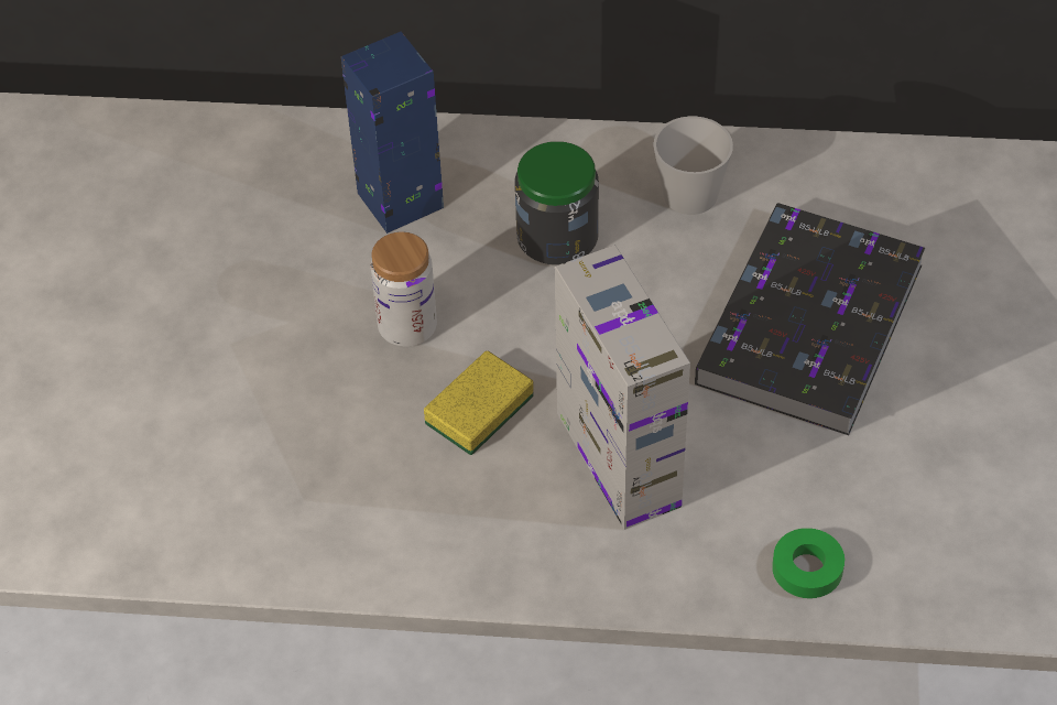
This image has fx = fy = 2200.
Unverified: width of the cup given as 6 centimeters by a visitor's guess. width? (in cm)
7
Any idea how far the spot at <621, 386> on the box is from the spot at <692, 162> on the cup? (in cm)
51
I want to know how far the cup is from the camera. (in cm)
246
